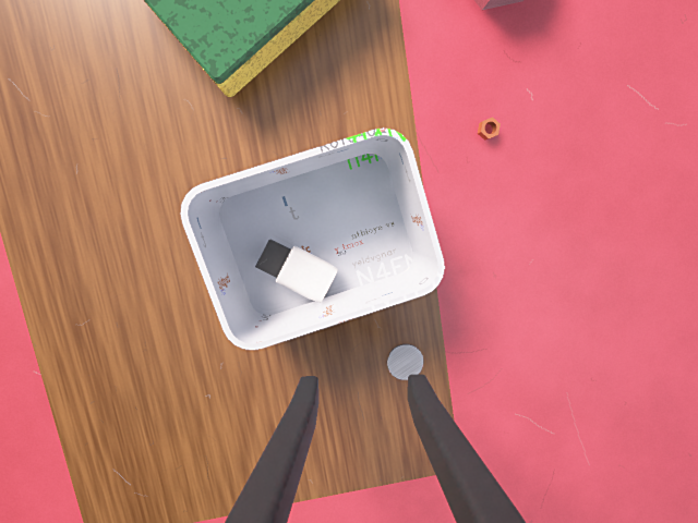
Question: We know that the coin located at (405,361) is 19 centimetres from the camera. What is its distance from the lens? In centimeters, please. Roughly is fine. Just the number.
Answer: 19

